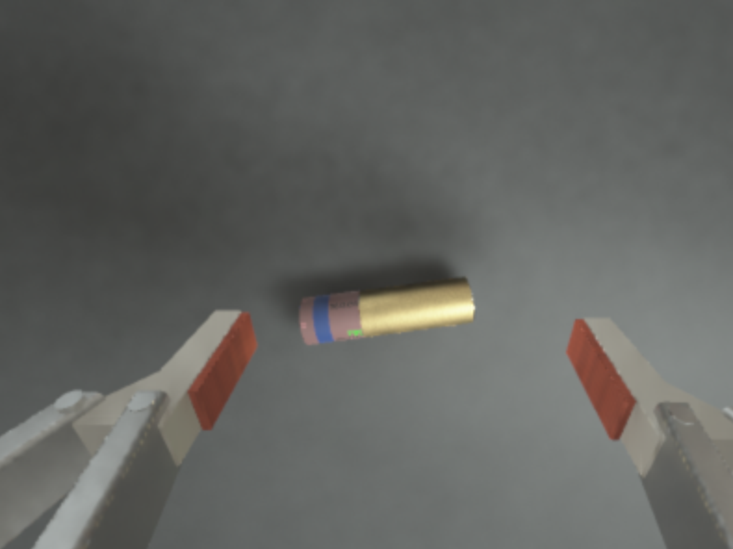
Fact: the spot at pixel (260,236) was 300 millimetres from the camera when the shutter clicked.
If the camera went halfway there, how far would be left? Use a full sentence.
Going by the figure you gave, it's 150 millimetres.
